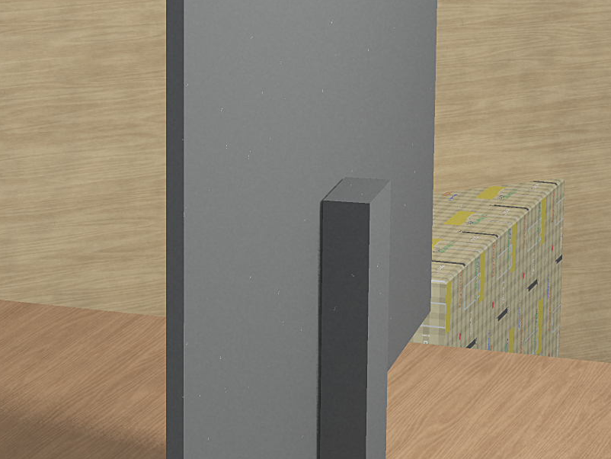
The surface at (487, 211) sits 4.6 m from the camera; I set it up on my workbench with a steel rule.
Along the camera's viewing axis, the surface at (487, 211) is 4.6 m out.
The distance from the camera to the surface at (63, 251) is 4.41 m.
